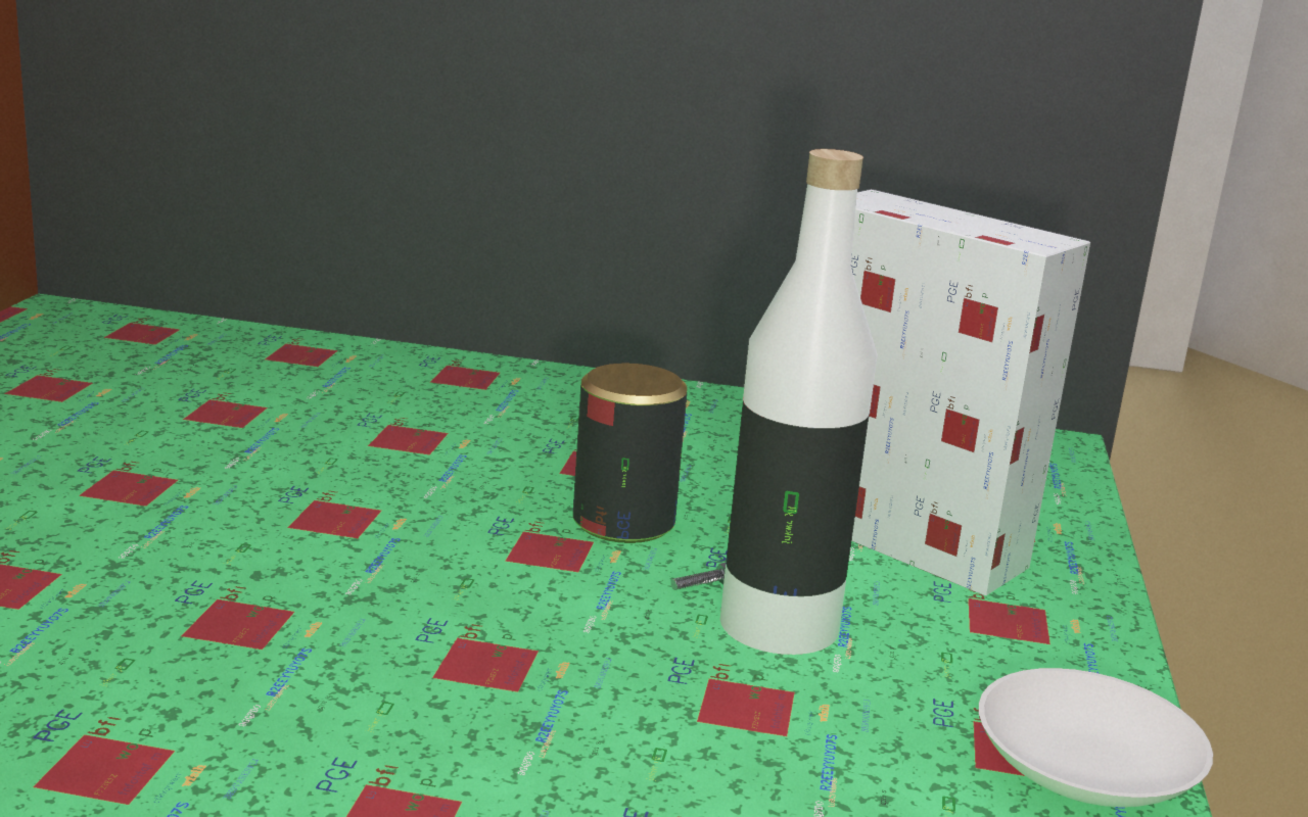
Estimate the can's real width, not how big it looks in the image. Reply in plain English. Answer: It's about 72 mm across.
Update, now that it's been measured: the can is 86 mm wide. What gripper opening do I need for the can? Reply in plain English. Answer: 86 mm wide.
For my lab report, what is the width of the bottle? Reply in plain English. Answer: 88 mm
